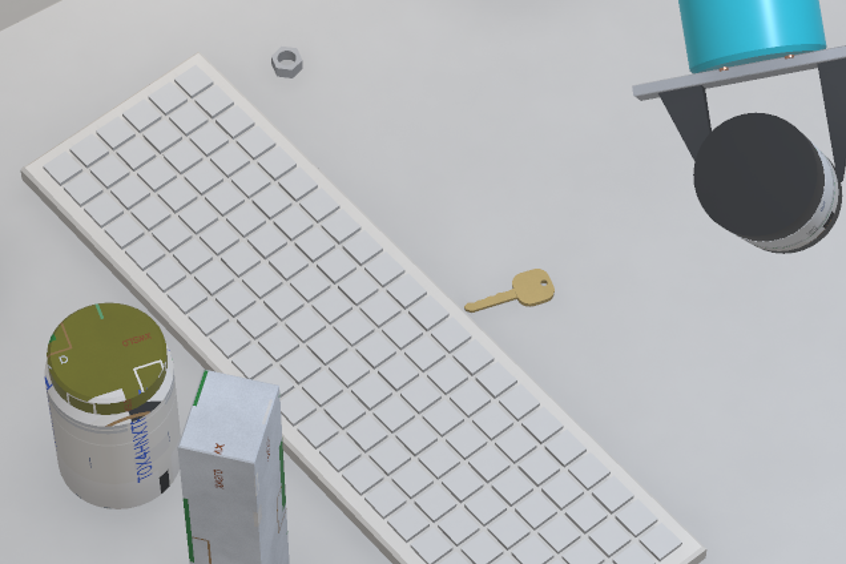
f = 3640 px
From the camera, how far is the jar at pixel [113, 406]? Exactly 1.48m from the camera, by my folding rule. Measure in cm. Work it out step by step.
Depth = 148.0 cm (your figure)
There's nothing to calculate: the depth is 148.0 cm.
